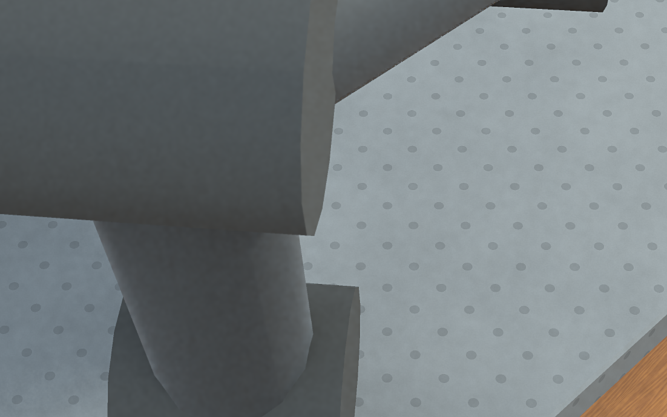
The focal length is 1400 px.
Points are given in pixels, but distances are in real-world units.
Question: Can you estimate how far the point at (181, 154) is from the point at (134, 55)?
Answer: The segment joining the point at (134, 55) and the point at (181, 154) has a length of 1.1 inches.

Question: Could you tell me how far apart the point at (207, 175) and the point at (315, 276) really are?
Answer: A straight line from the point at (207, 175) to the point at (315, 276) would be 15.9 inches long.

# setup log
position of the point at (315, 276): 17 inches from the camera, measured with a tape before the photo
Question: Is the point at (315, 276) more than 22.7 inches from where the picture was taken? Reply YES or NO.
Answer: NO.

